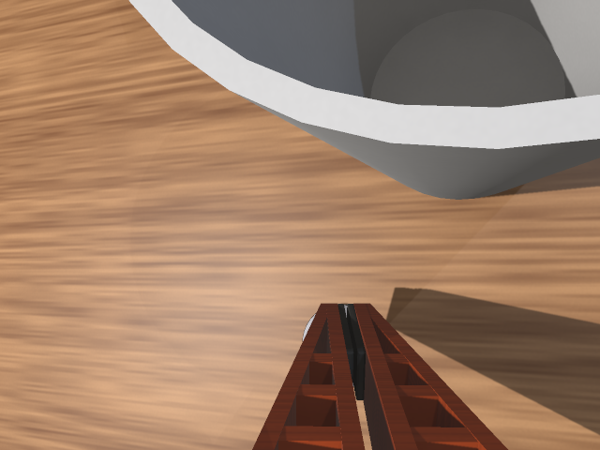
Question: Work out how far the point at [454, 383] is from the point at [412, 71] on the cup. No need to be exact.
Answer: I'd say 9 centimetres.

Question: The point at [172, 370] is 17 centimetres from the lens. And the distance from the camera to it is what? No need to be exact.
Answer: 17 centimetres, as you mentioned.

